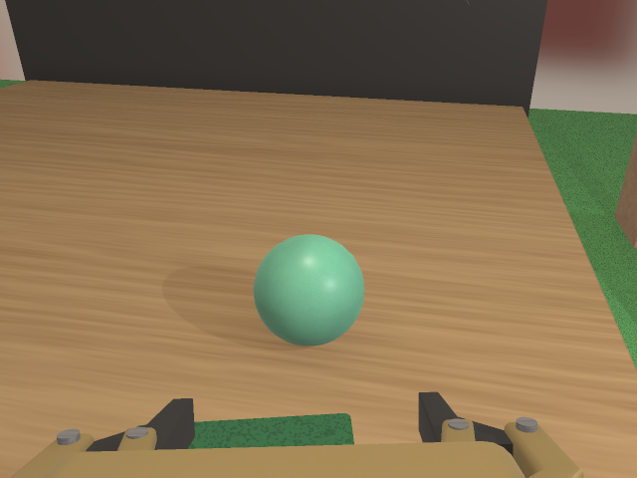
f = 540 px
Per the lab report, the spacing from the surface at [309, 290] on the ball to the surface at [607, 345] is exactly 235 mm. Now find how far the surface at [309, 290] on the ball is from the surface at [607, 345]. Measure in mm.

235 mm

